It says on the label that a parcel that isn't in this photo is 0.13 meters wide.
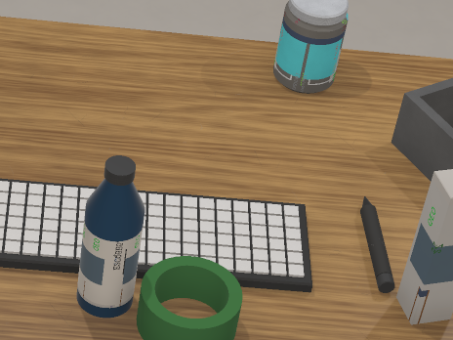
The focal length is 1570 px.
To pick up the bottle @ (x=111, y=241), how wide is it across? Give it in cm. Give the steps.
Distance from the camera ≈ 156.5 cm
Opposite edges: (83, 232), (140, 240)
Size in pixels = √((140 - 83)² + (240 - 232)²) = 58 px
Real size = distance from the camera · size in pixels / focal length = 156.5 · 58 / 1570 = 5.8 cm
